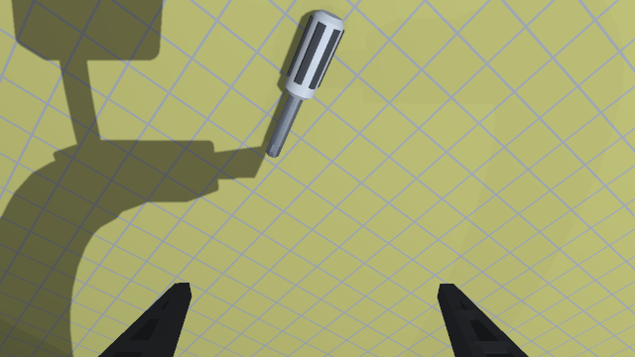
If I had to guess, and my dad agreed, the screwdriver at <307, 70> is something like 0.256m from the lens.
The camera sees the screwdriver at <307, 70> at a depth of 0.239m.
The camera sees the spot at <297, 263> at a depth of 0.35m.
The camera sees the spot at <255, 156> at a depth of 0.293m.
